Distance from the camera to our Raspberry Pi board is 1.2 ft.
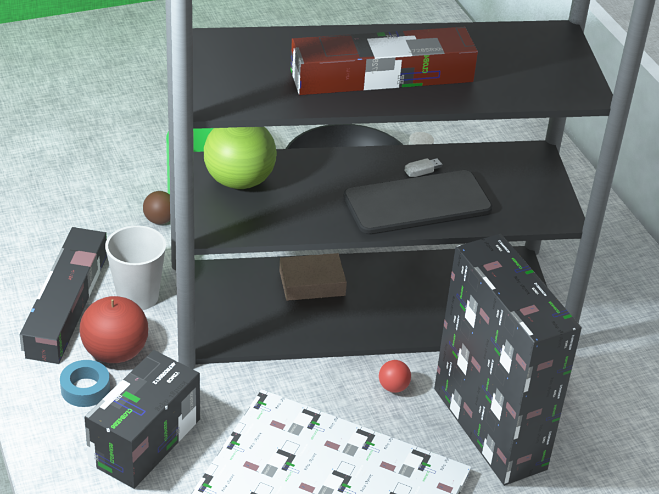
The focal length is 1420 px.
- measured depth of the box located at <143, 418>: 4.8 ft
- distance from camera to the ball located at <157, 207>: 5.8 ft
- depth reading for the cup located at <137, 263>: 5.3 ft
